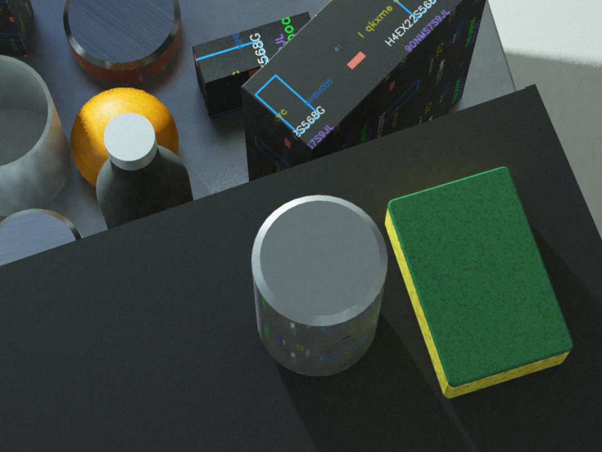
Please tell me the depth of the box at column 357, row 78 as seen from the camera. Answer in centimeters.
102.9
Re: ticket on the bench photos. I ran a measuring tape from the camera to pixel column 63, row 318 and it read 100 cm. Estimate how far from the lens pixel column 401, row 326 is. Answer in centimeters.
99.9
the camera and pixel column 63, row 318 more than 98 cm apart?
Yes.
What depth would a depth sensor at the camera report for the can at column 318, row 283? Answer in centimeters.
87.2
